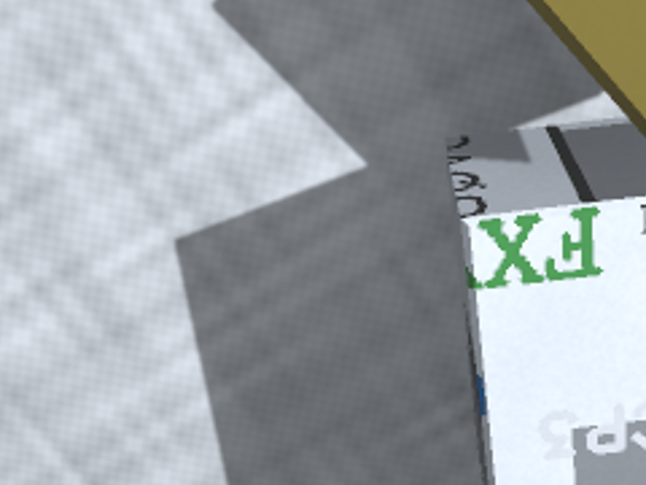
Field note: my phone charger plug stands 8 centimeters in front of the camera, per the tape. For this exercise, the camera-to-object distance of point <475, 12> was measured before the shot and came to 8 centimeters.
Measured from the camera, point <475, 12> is 8 centimeters away.
